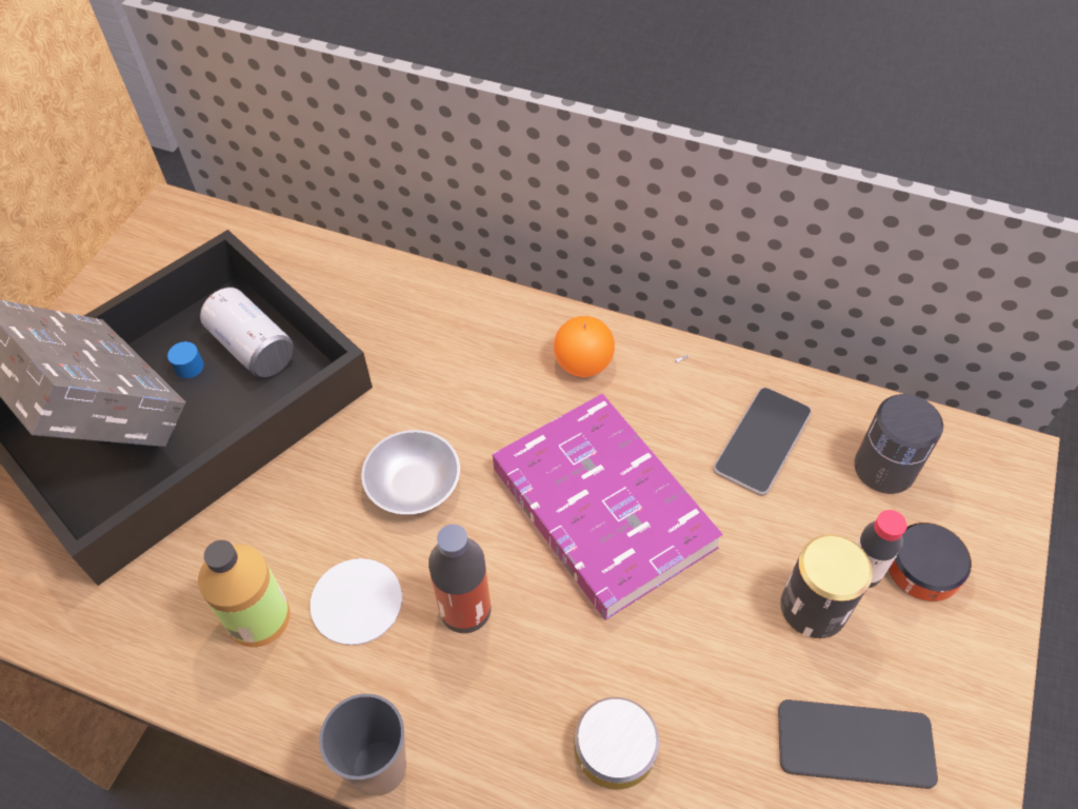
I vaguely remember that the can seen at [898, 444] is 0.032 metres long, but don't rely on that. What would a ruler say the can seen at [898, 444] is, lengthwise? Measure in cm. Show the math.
Depth ~ 113.6 cm
Endpoints: (875, 490), (921, 398)
Apparent span = sqrt((921 - 875)**2 + (490 - 398)**2) = 103 px
Focal length ~ 980 px
Actual span = depth * apparent span / focal length = 113.6 * 103 / 980 = 11.9 cm
